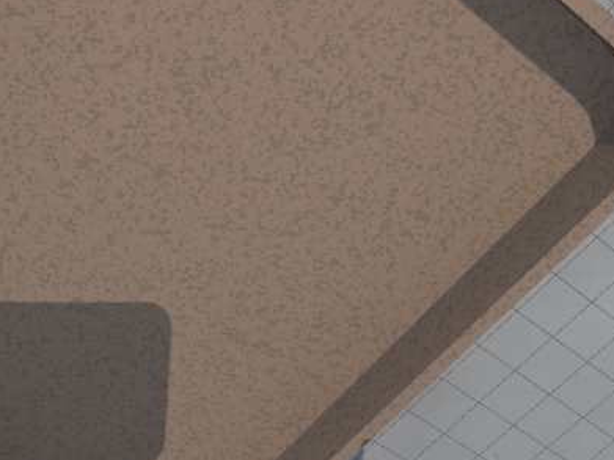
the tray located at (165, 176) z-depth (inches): 7
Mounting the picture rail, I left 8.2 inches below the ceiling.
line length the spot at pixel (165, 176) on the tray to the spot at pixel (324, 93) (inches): 1.5
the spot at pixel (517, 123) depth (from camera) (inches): 7.1
